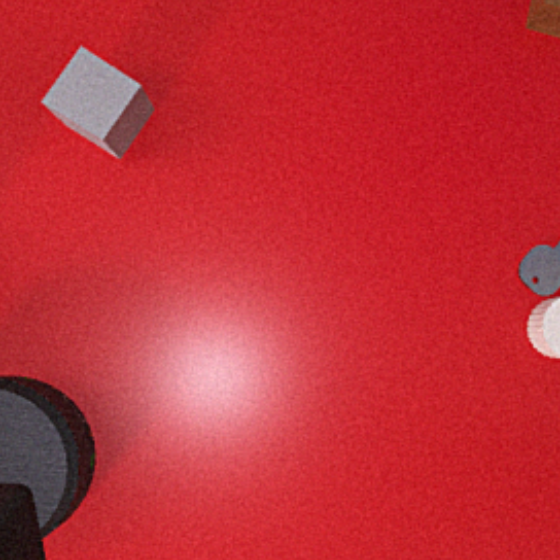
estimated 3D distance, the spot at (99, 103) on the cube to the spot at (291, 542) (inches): 9.5
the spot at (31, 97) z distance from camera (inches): 14.5
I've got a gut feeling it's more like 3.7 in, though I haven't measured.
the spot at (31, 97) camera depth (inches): 14.5
